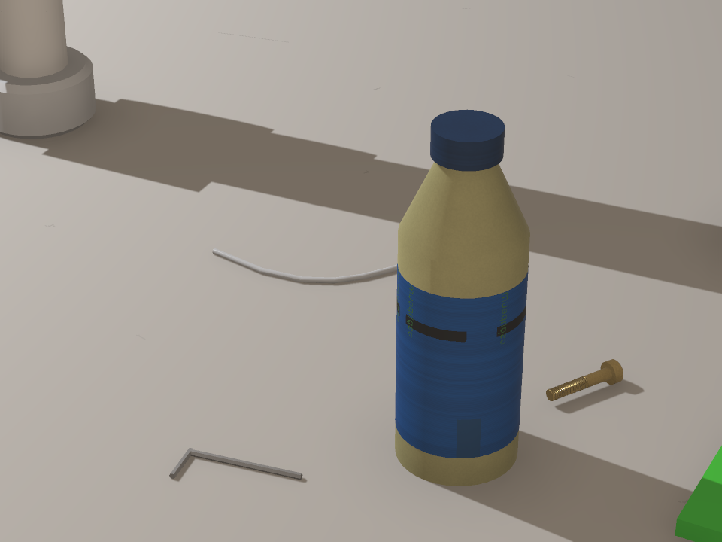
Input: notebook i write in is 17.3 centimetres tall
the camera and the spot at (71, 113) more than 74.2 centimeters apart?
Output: yes
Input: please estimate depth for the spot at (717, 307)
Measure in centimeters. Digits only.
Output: 92.2
